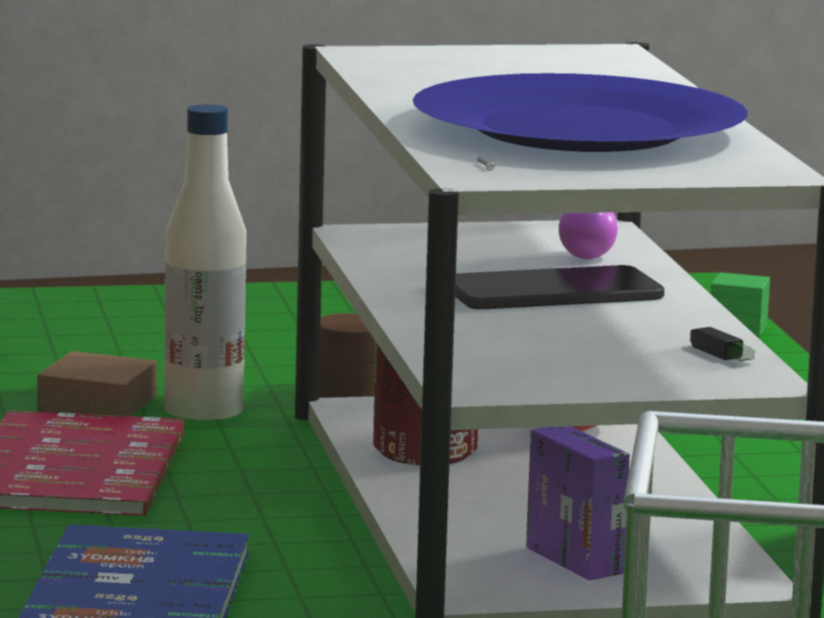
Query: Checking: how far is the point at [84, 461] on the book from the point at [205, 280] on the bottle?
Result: 0.19 m
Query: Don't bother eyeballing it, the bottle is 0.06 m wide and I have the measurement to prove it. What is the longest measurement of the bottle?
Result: 0.24 m
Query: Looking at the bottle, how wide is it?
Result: 0.06 m
